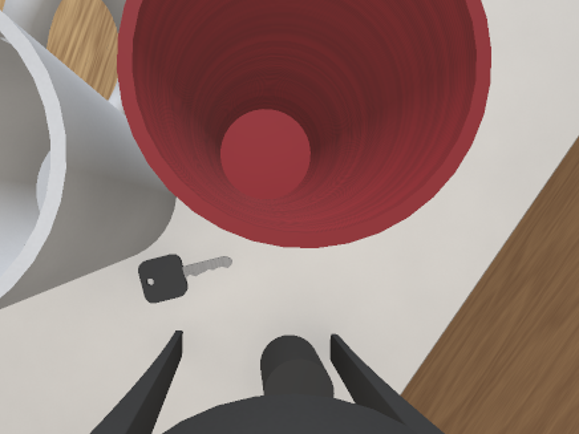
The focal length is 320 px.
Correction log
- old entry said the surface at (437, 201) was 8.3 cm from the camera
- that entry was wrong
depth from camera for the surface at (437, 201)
about 18.3 cm

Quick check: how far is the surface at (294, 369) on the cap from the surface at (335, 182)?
about 8.5 cm

